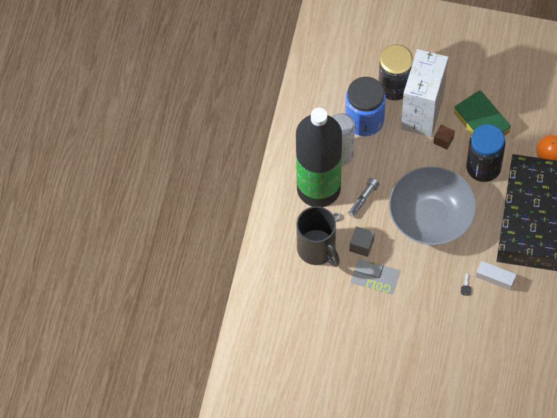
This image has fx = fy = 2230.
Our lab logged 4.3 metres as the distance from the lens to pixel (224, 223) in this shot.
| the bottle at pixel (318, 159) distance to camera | 3.44 metres. |
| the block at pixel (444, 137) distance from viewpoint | 3.62 metres. |
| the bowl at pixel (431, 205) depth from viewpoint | 3.59 metres. |
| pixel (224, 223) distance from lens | 4.3 metres. |
